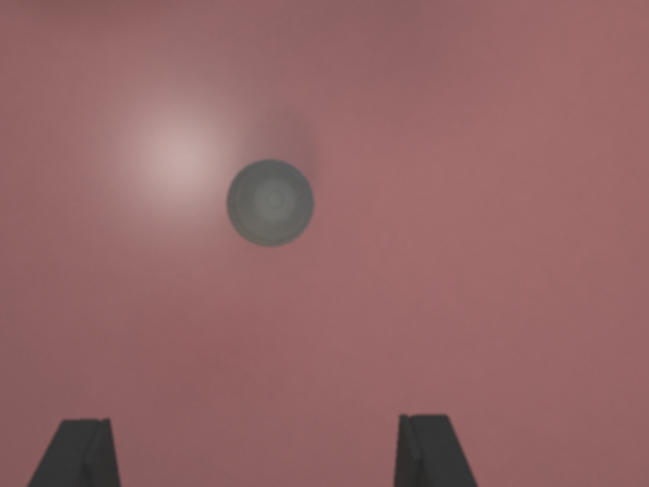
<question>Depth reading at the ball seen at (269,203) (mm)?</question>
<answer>228 millimetres</answer>
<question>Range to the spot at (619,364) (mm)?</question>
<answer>305 millimetres</answer>
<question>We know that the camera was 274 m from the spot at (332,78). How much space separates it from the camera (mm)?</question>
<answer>Roughly 274 millimetres. The 274 m figure must have the wrong number or unit.</answer>
